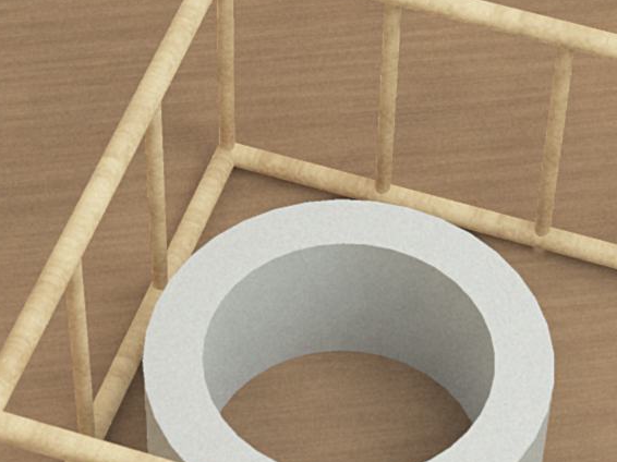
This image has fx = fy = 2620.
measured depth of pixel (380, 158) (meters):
0.76
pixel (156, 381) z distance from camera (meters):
0.67
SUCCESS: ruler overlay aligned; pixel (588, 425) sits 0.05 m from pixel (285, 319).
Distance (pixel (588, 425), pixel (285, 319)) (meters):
0.05
